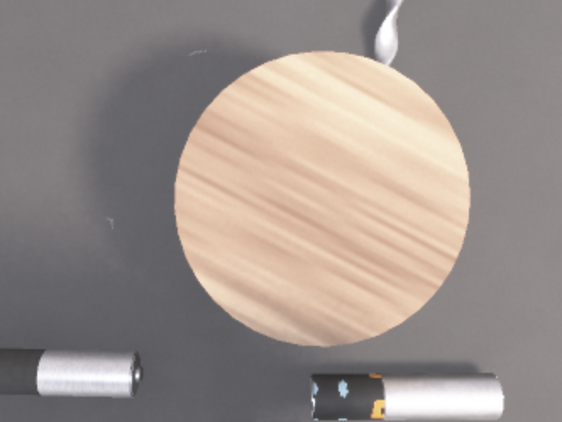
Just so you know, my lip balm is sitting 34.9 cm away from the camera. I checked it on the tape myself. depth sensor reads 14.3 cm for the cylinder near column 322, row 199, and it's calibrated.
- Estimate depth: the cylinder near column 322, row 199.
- 14.3 cm
